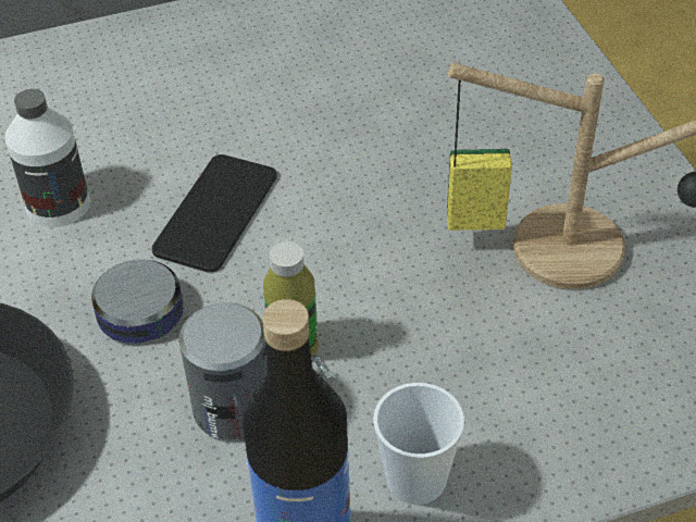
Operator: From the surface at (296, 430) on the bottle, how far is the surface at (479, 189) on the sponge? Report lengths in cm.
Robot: 41
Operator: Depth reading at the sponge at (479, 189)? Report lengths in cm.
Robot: 118.9
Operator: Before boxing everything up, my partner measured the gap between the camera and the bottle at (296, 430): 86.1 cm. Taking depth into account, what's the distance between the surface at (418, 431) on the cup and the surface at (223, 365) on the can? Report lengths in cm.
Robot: 18
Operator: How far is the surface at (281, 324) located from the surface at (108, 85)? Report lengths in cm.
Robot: 72.7
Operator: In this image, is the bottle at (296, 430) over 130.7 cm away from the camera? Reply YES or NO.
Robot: NO
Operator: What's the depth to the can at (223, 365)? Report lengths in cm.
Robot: 102.9
